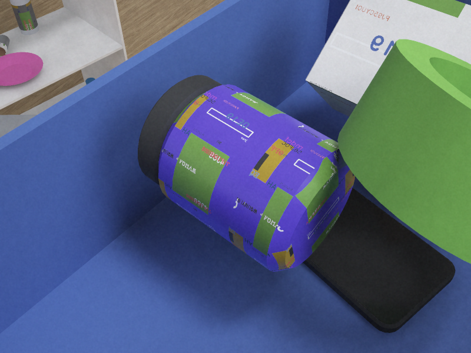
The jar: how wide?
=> Approximately 6.6 cm.
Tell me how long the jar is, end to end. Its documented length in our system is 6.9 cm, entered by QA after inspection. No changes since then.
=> 6.9 cm.
